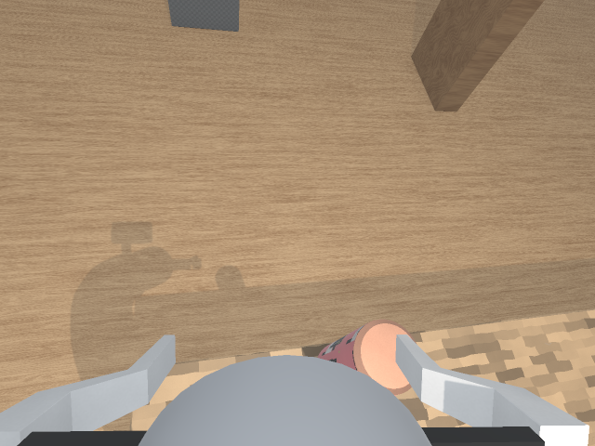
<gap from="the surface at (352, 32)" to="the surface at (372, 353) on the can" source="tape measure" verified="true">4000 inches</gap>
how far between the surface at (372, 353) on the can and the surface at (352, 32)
Roughly 82.9 inches. The 4000 inches figure must have the wrong number or unit.
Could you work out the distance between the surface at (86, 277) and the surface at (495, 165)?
70.4 inches.
